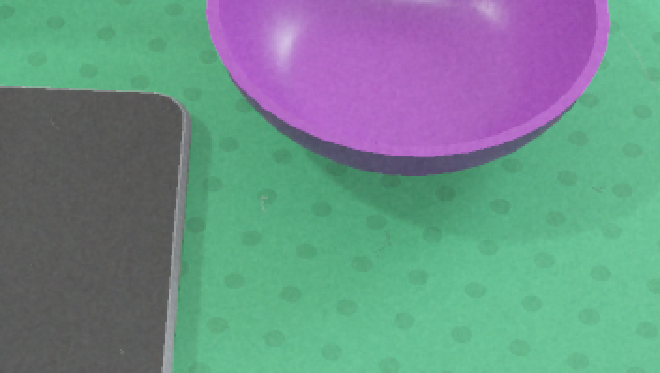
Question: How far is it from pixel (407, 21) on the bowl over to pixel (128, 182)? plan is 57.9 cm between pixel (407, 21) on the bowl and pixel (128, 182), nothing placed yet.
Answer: around 9.1 cm

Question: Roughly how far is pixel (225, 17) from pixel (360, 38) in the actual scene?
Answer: around 4.2 cm

